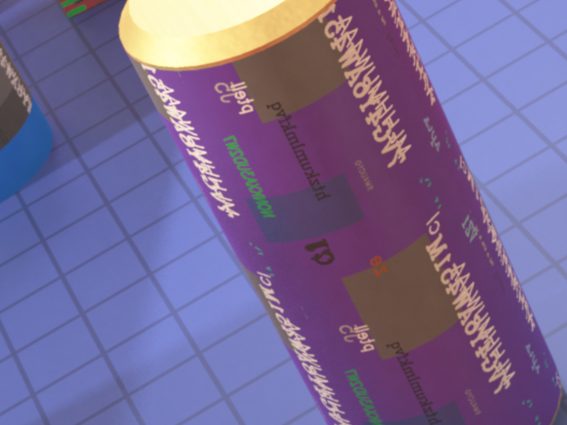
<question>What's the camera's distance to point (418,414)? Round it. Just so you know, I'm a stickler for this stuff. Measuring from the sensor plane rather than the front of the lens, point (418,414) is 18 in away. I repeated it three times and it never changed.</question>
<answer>It's 18 in away.</answer>
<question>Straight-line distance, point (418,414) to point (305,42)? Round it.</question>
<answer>Straight line: 4 in.</answer>
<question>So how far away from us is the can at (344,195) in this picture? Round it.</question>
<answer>That's 17 in.</answer>
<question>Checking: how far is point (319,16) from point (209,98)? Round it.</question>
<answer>Straight line: 1 in.</answer>
